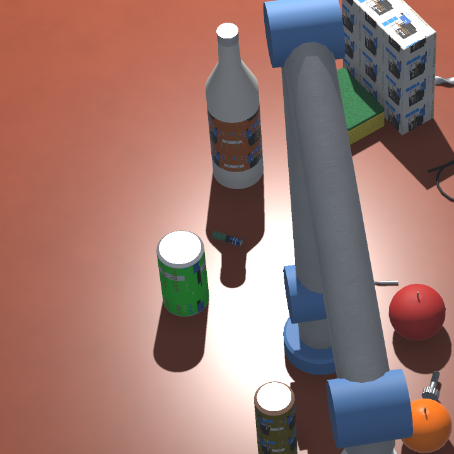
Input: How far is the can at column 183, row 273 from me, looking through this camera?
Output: Around 287 centimetres.
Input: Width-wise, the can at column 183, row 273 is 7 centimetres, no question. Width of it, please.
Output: 7 centimetres.
